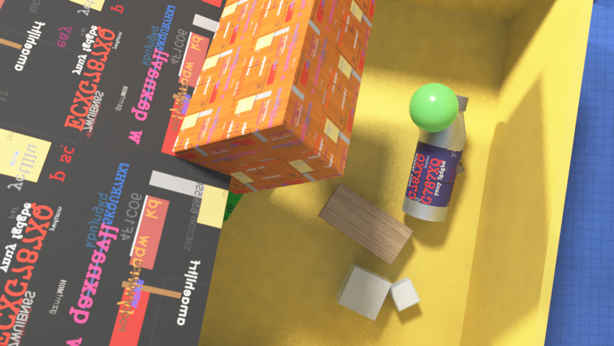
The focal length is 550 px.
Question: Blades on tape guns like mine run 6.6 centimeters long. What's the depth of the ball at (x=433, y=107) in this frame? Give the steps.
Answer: Physical size ~ 4.2 cm
Endpoints: (408, 107), (458, 107)
Apparent size = 458 - 408 = 50 px
Distance from the camera = focal length * physical size / apparent size = 550 * 4.2 / 50 = 46.2 cm
